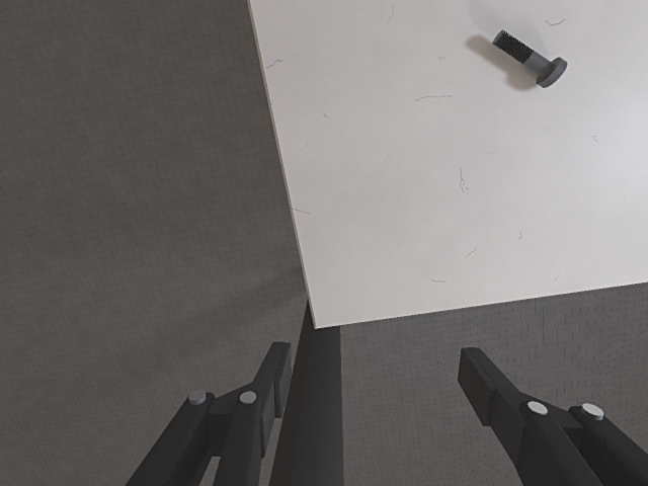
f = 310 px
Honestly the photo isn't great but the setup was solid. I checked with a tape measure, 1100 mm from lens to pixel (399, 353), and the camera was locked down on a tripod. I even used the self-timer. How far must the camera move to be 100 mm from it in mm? 1000
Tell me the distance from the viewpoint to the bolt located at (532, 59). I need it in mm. 152
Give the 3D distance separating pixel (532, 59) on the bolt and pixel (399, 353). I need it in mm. 1076
